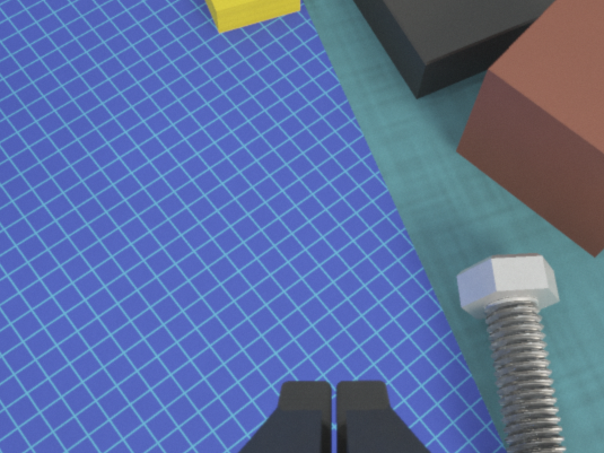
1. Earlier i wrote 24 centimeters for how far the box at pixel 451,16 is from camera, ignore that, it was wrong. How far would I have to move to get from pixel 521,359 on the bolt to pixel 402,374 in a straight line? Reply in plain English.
The segment joining pixel 521,359 on the bolt and pixel 402,374 has a length of 4.4 centimeters.
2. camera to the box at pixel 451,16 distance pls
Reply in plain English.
The distance from the camera to the box at pixel 451,16 is 31.7 centimeters.
